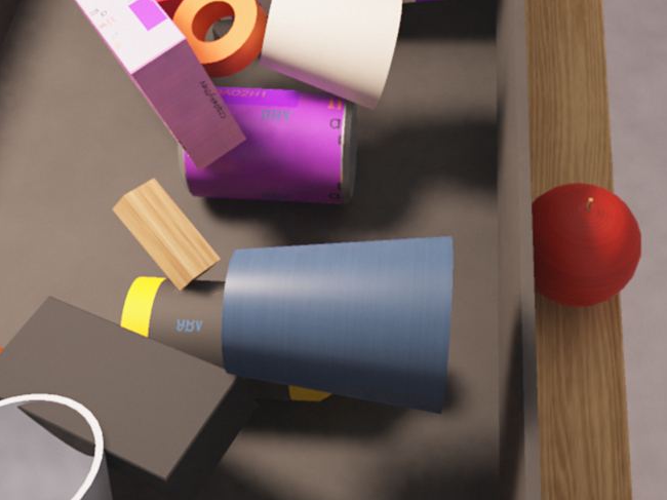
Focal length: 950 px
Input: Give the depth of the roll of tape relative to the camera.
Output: 613 mm
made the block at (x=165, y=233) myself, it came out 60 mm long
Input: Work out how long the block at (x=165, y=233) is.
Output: 60 mm
